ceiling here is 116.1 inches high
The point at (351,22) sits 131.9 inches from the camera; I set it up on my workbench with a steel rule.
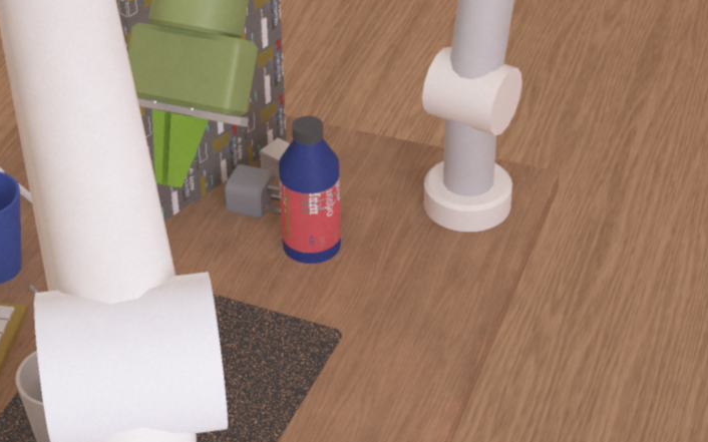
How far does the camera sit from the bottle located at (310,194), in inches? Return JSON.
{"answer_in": 63.5}

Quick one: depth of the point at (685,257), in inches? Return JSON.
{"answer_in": 109.6}

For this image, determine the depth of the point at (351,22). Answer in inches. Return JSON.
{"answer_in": 131.9}

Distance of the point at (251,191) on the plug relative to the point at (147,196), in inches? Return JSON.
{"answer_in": 37}

